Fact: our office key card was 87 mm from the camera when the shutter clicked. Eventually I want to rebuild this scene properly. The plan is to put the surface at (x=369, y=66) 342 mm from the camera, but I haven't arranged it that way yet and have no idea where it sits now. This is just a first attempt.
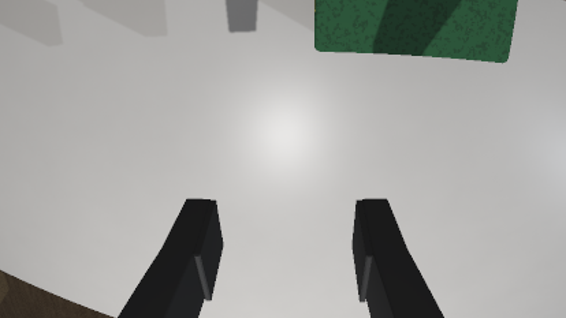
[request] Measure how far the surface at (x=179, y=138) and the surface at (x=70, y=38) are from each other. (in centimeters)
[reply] 9.7
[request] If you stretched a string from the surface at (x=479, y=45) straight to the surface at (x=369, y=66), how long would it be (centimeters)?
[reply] 6.4
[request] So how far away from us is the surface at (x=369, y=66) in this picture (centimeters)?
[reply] 21.2
